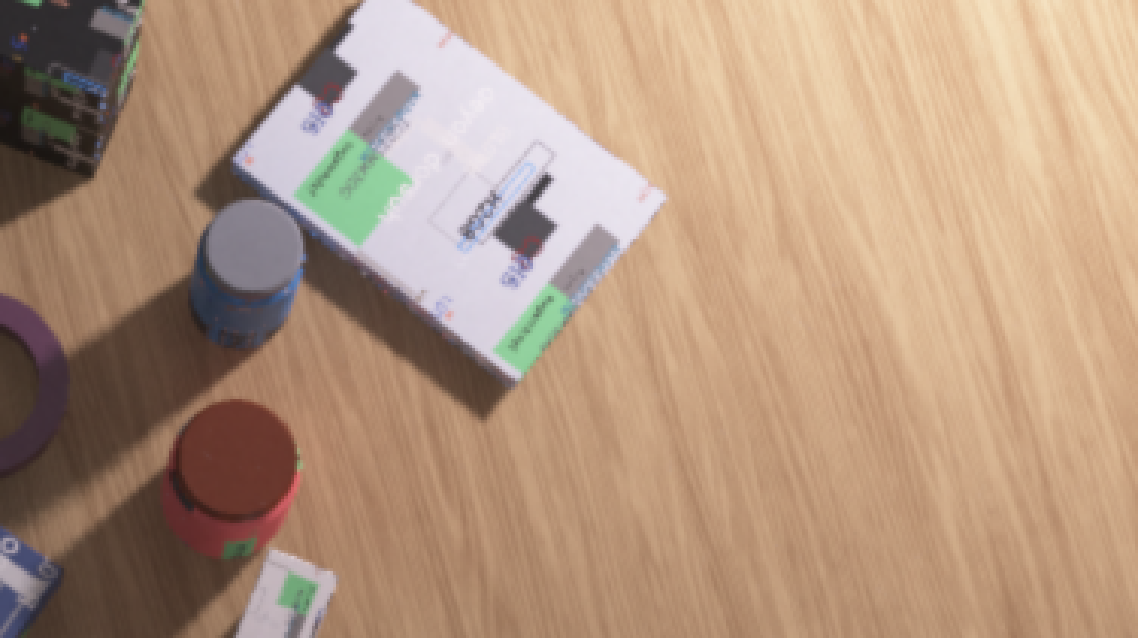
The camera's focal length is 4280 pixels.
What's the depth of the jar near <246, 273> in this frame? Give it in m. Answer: around 2.37 metres
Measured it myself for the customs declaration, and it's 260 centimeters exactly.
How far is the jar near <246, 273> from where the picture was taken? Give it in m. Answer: 2.6 metres
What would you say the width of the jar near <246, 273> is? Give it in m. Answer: around 0.06 metres
